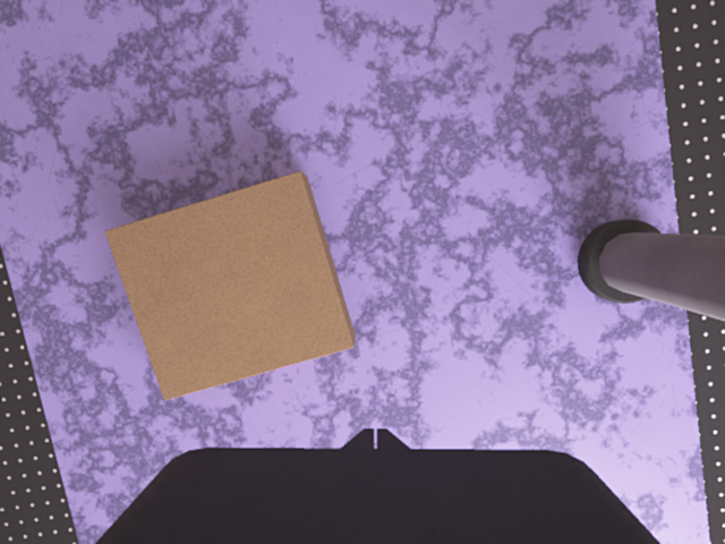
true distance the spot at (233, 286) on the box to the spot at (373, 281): 150 millimeters
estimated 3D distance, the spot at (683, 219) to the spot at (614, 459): 1223 millimeters
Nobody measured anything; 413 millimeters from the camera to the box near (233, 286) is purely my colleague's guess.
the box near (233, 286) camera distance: 443 millimeters
